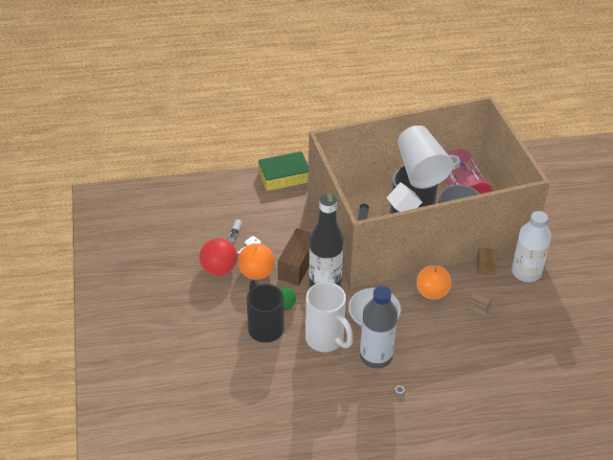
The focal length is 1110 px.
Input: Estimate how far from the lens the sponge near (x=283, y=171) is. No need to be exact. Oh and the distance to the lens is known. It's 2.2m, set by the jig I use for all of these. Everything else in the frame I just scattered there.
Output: 2.2m
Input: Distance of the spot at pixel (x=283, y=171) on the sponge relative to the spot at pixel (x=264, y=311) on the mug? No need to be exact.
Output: approx. 0.4m
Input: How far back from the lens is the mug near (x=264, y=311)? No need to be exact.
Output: approx. 1.9m
